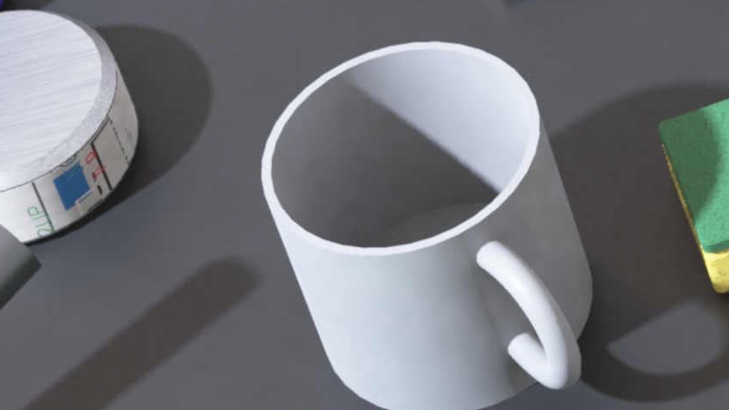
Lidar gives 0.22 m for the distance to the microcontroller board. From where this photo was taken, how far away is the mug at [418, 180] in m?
1.64 m
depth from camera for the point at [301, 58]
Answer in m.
1.72 m
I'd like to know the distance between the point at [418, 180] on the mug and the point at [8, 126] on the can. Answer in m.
0.15 m
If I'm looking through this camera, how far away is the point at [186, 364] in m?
1.63 m
